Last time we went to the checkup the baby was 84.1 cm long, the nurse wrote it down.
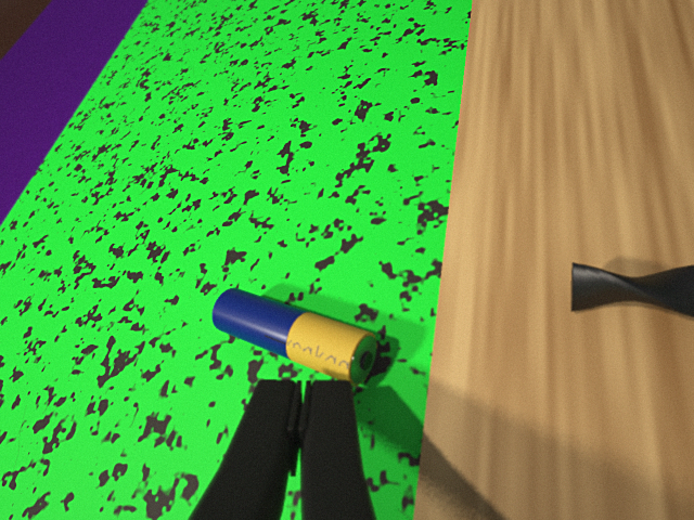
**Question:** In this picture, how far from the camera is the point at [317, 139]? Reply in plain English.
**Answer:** The point at [317, 139] is at a depth of 17.5 cm.

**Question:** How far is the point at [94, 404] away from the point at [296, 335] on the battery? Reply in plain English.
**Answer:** The point at [296, 335] on the battery and the point at [94, 404] are 8.4 cm apart.

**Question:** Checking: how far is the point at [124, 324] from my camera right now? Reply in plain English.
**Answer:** The distance between the lens and the point at [124, 324] is 15.9 cm.

